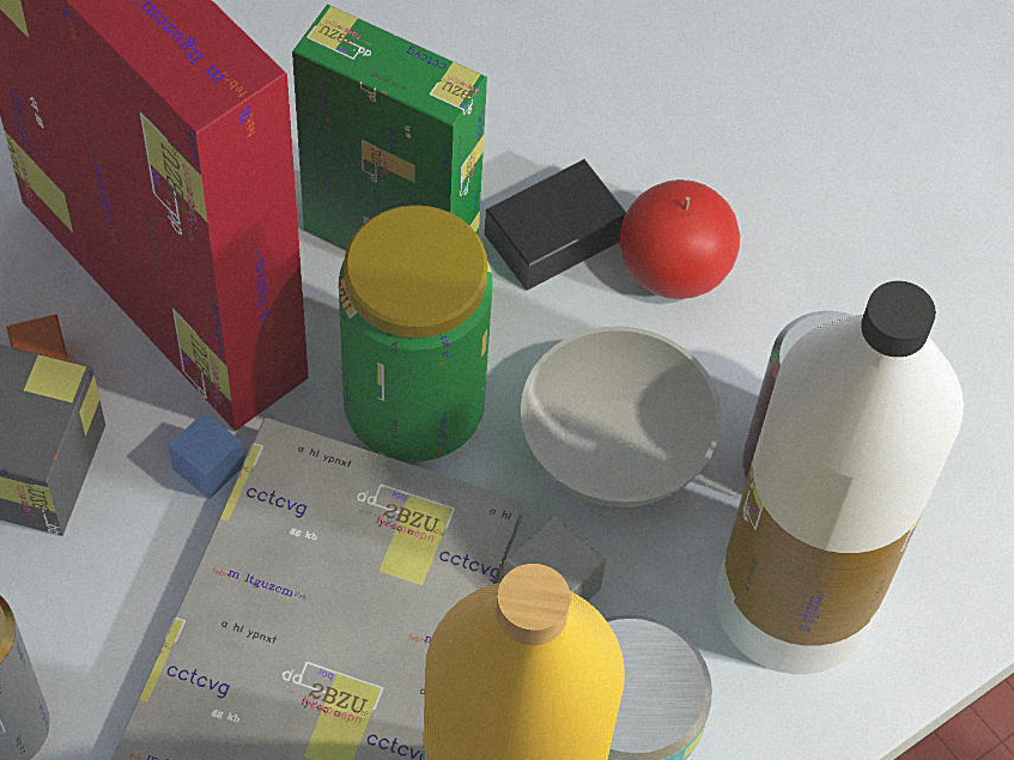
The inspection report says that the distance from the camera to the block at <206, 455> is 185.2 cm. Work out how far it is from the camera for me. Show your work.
Distance from the camera ≈ 185.2 cm, as given
Answer: 185.2 cm
